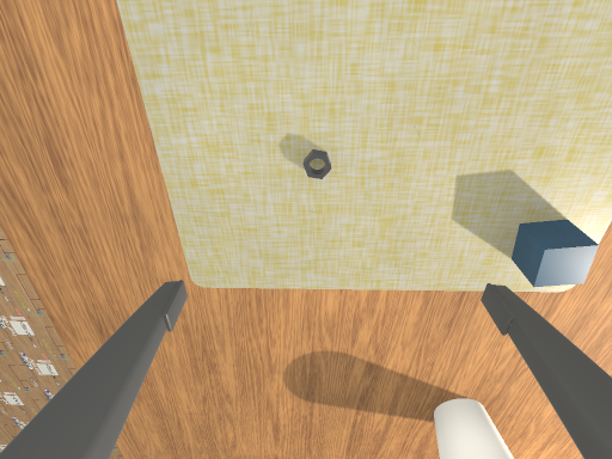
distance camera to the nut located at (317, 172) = 0.218 m
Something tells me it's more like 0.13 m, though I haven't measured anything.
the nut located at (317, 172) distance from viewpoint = 0.218 m
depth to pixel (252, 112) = 0.204 m
